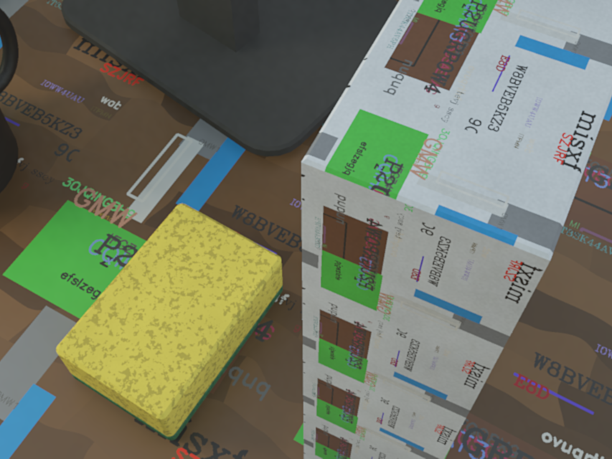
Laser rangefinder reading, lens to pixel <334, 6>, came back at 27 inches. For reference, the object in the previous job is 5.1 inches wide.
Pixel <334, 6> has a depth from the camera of 27 inches.
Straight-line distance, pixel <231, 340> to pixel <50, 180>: 8.2 inches.
